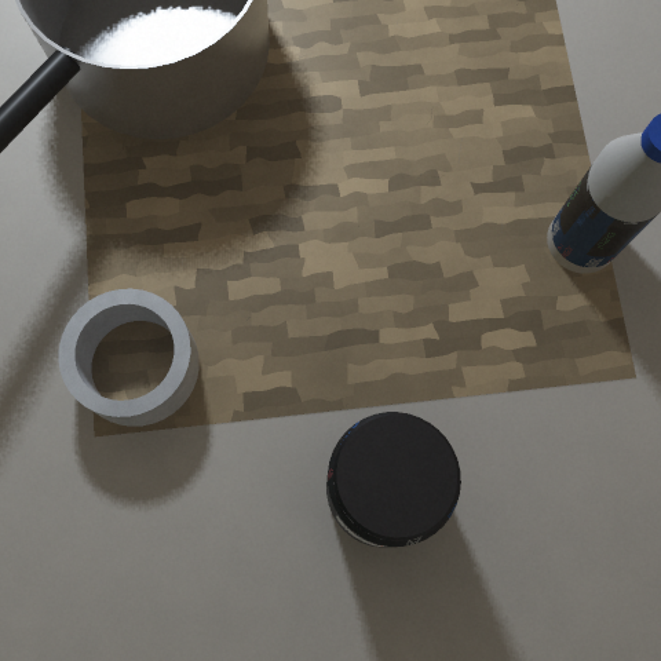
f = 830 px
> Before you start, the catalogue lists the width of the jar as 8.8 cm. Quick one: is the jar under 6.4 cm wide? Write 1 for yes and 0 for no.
0
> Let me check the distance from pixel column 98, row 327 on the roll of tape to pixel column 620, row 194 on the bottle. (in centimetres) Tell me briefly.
It comes to 40.5 cm.
